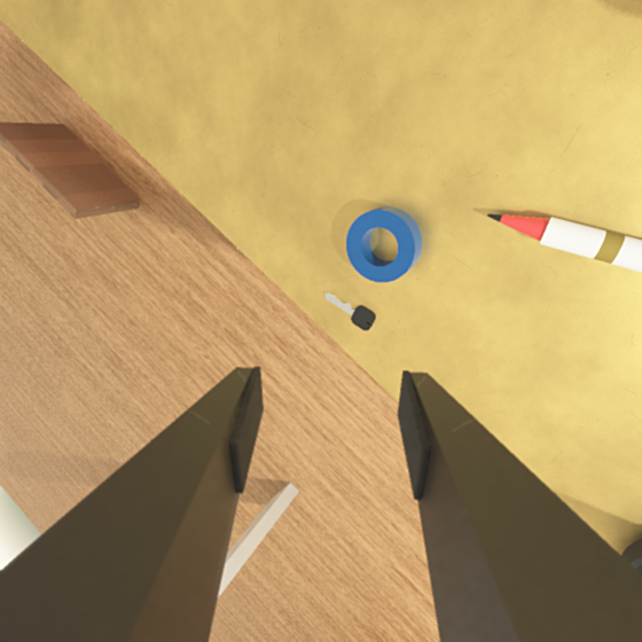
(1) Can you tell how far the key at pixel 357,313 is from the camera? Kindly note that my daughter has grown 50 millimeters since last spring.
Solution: 381 millimeters
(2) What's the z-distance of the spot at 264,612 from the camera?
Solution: 2084 millimeters
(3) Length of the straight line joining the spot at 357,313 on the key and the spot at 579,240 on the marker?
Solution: 184 millimeters
